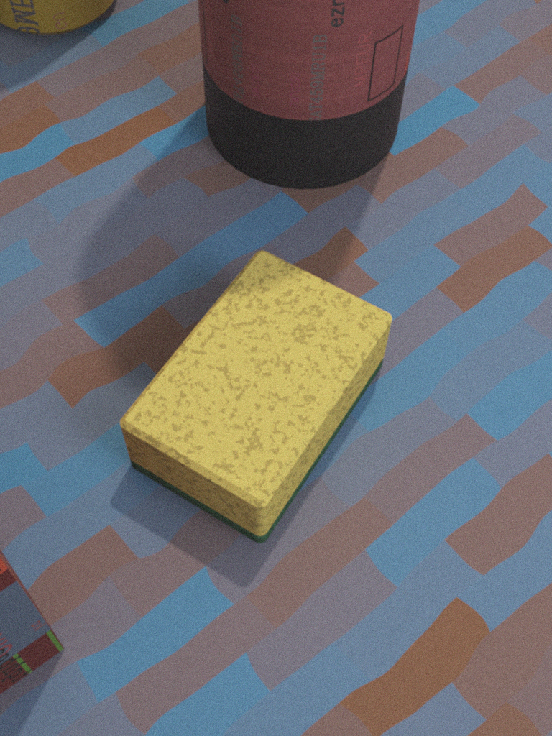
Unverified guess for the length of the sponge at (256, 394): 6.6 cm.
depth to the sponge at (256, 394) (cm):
30.5
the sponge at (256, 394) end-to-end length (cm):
9.2
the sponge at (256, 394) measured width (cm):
6.4
